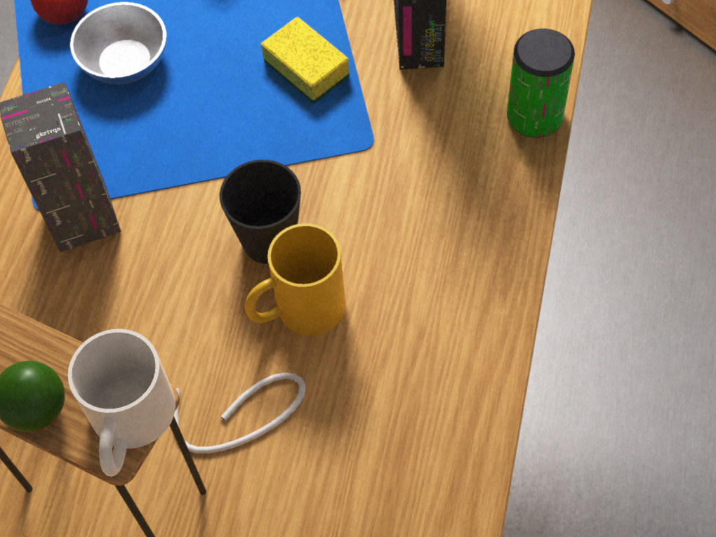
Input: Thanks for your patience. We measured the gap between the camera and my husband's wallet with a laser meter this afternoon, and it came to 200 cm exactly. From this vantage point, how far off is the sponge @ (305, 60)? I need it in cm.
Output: 146.7 cm.
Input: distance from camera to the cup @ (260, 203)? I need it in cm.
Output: 138.1 cm.
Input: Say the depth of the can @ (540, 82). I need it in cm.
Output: 135.2 cm.
